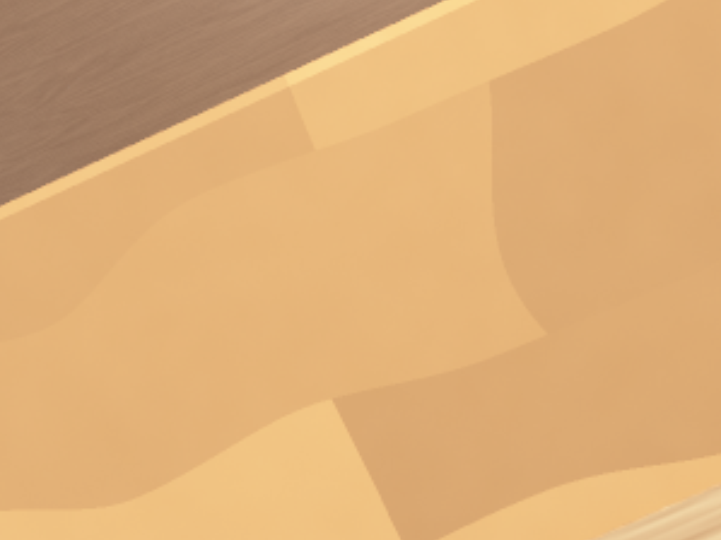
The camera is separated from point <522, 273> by 16 centimetres.
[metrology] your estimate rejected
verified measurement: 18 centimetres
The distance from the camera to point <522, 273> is 18 centimetres.
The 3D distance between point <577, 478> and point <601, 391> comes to 2 centimetres.
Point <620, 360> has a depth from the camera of 18 centimetres.
